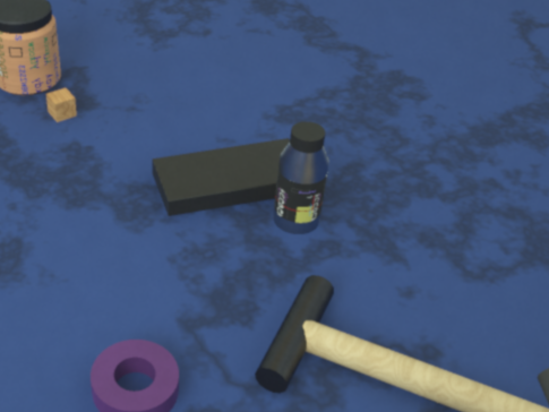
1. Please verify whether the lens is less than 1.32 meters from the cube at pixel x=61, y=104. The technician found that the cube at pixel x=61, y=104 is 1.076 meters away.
yes
